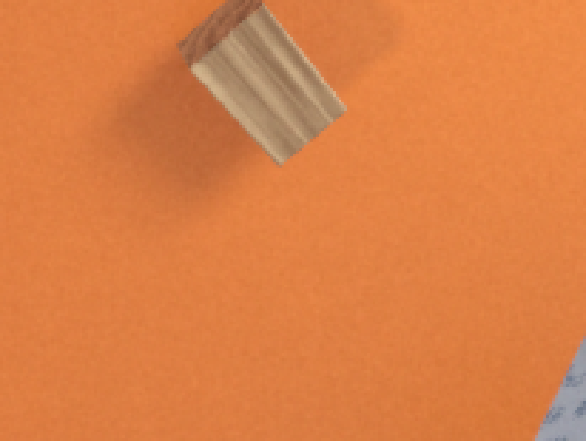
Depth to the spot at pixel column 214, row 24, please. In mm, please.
362 mm

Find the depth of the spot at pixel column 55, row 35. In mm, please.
358 mm

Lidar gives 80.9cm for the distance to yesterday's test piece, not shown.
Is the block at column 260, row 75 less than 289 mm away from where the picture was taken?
no

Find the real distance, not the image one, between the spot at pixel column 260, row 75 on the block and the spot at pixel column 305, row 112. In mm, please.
30 mm

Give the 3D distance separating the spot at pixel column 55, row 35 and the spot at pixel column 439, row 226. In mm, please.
244 mm

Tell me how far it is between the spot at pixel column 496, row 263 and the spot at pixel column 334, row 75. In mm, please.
176 mm

